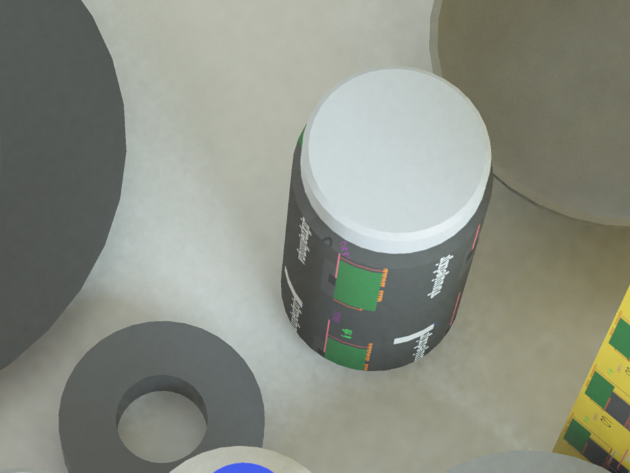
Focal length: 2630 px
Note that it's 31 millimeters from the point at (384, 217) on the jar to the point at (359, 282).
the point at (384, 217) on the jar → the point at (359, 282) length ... 31 millimeters
